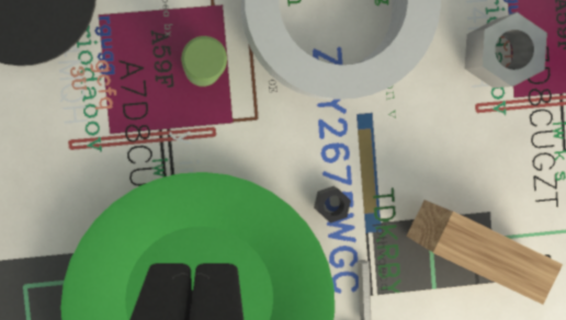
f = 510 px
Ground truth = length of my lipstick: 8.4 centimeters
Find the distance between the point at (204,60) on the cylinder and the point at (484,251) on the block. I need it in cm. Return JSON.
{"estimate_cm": 19.4}

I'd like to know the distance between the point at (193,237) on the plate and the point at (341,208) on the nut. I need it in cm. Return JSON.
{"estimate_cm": 9.4}

